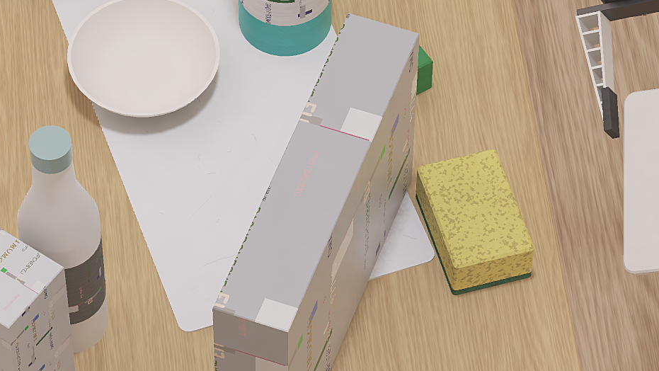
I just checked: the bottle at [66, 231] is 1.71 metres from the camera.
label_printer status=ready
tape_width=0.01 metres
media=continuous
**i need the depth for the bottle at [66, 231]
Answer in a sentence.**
The camera sees the bottle at [66, 231] at a depth of 1.71 metres.

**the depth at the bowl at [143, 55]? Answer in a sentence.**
The range from the camera to the bowl at [143, 55] is 1.92 metres.

